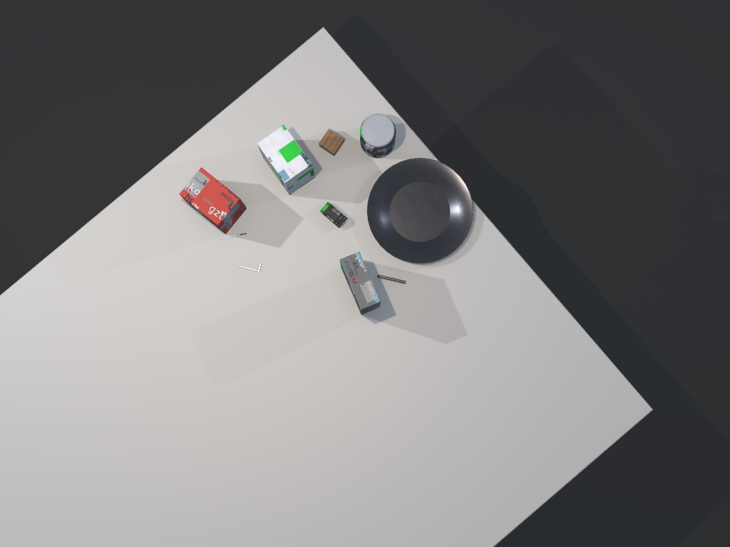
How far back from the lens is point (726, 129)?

12.4 feet

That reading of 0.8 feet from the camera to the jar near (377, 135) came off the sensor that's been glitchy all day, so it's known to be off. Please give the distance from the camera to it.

9.4 feet

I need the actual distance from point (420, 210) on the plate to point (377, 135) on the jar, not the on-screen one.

0.6 feet

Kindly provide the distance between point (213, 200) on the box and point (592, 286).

4.1 feet

